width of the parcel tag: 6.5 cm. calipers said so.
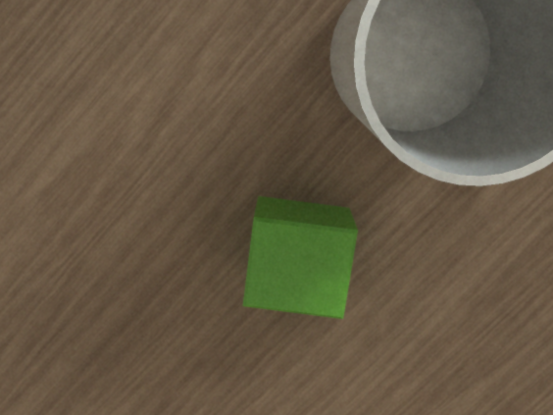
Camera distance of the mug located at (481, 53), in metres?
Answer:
~0.27m
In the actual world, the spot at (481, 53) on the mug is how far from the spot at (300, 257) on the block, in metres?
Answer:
~0.123m
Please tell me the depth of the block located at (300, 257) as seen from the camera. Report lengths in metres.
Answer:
~0.258m
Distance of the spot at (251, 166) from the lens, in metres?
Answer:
~0.289m
